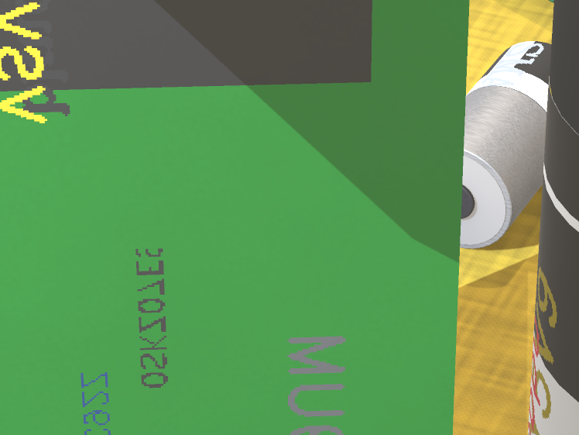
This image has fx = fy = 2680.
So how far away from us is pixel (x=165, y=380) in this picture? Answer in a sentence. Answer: It's roughly 0.364 metres from the lens.
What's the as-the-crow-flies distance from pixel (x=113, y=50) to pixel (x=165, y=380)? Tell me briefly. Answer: Roughly 0.052 metres in a straight line.
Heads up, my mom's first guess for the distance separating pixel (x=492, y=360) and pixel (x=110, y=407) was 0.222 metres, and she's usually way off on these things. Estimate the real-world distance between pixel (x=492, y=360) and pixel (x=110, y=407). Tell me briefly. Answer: Close to 0.203 metres.
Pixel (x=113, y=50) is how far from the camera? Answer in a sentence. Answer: It's about 0.335 metres away.
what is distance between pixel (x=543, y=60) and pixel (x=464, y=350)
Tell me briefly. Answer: Just about 0.081 metres.
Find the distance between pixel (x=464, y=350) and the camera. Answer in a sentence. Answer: I'd say 0.561 metres.
